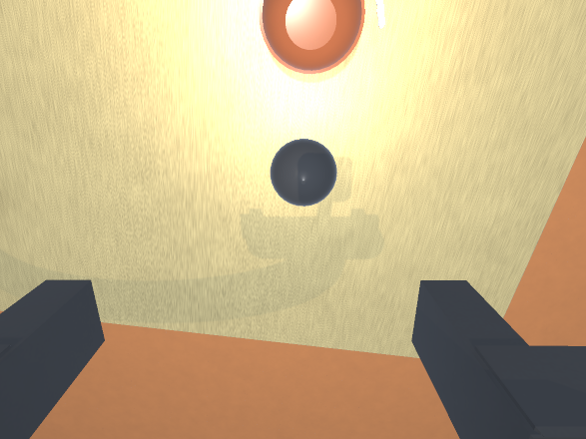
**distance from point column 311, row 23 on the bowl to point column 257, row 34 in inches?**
2.2

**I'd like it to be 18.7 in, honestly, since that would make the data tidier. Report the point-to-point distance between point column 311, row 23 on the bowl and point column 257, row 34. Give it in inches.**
2.2

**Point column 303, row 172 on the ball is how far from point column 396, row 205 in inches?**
5.7

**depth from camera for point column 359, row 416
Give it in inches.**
65.2

